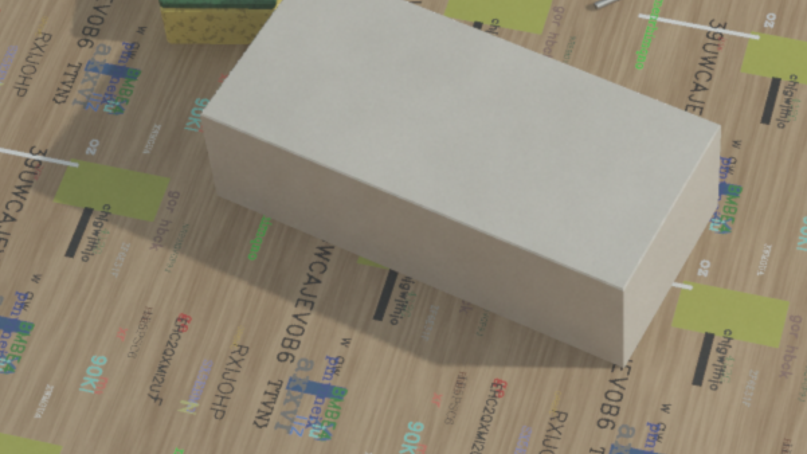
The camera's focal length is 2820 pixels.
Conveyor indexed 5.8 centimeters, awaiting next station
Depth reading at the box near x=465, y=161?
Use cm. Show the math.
Physical span: about 23.3 cm
Edge pixels: (238, 62), (690, 254)
Span in pixels = sqrt((690 - 238)^2 + (254 - 62)^2) = 491 px
Distance = focal length * physical span / span in pixels = 2820 * 23.3 / 491 = 133.8 cm
